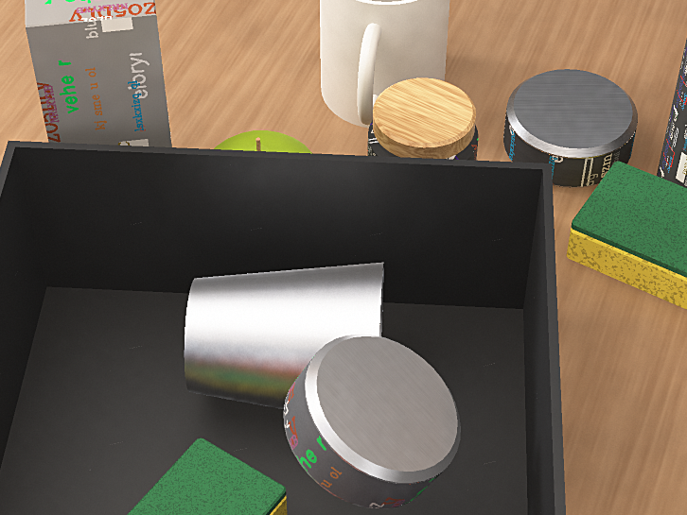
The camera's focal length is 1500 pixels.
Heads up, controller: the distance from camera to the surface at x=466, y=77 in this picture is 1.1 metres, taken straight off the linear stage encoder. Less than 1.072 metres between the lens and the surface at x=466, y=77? No
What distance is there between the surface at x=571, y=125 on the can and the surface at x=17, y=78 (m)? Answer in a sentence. The 3D distance between the surface at x=571, y=125 on the can and the surface at x=17, y=78 comes to 0.403 metres.
